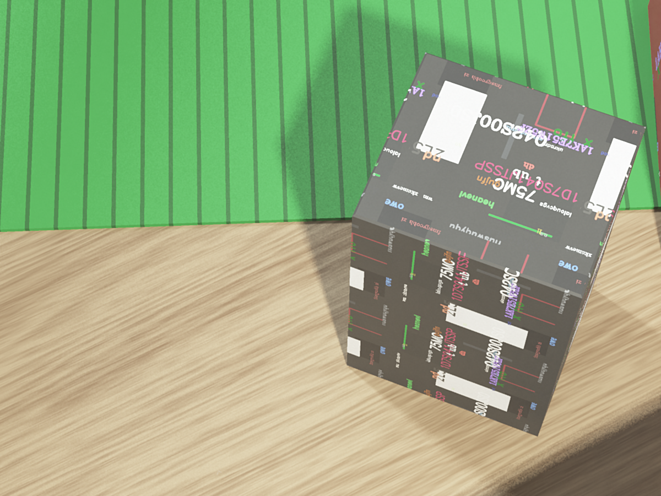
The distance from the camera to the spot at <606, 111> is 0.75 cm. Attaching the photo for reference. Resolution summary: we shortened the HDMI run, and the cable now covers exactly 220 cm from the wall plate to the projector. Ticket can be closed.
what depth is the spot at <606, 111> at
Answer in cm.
I think there's been a mix-up: it looks like 72.9 cm, not 0.75 cm.
